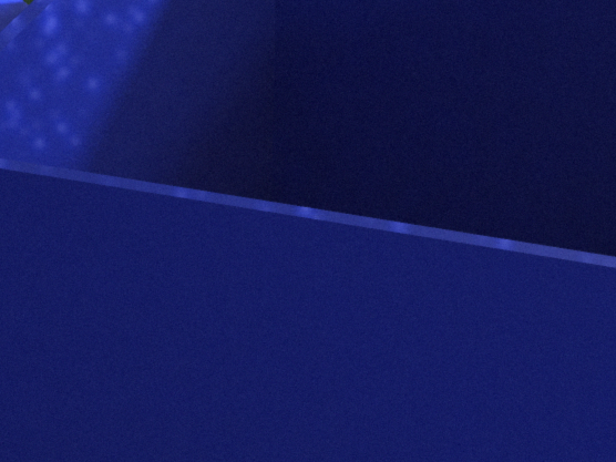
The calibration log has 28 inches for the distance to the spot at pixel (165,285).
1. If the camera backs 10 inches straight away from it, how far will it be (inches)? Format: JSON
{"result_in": 38}
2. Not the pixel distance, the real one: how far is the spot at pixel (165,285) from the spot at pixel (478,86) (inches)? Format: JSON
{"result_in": 15.2}
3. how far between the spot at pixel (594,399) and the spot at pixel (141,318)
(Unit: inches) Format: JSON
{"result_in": 5.3}
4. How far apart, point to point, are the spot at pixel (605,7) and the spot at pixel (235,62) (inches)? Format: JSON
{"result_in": 6.2}
